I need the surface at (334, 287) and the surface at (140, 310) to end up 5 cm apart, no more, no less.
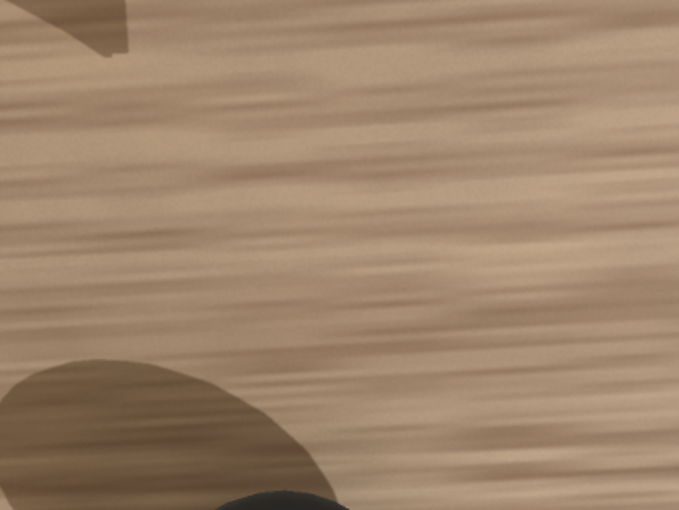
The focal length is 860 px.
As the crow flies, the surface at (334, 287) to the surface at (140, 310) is 4 cm.
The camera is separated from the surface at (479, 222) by 18 cm.
